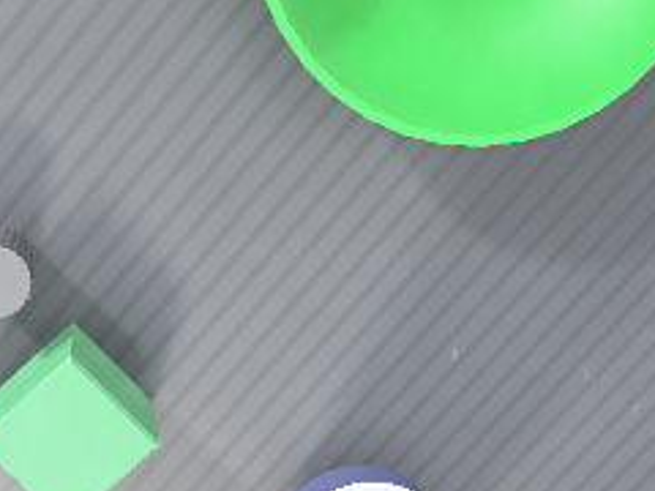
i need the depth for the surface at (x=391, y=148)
14in
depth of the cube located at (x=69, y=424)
12in
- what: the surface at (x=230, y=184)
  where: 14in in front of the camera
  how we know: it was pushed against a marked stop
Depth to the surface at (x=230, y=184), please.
14in
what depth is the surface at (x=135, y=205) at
14in
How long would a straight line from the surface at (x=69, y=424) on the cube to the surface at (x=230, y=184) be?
4in
